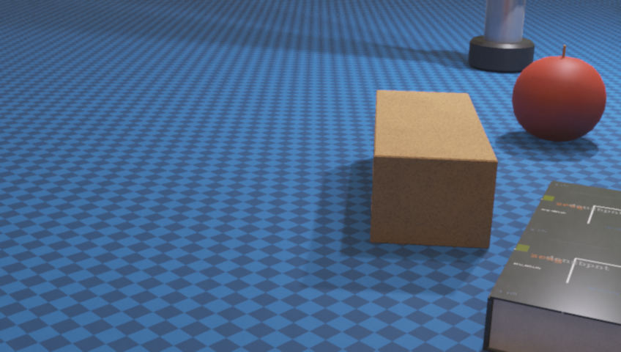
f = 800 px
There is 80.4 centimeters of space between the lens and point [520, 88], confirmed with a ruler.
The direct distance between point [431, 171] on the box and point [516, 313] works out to 14.8 centimeters.
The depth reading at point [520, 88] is 80.4 centimeters.
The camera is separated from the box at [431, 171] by 54.9 centimeters.
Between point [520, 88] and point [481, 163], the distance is 28.7 centimeters.
